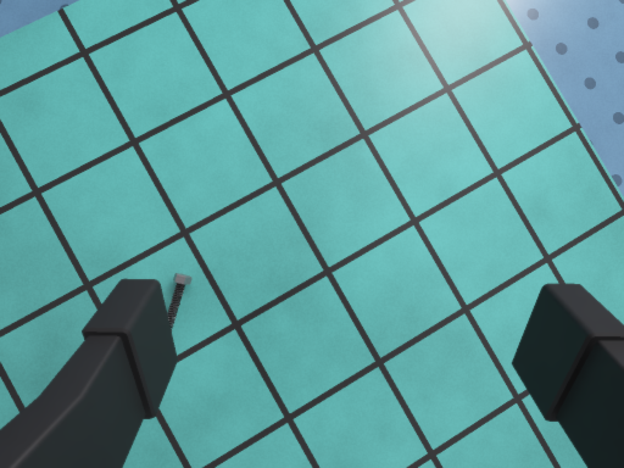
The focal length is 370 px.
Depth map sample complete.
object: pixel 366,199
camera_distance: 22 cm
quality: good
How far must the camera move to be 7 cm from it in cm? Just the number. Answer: 15
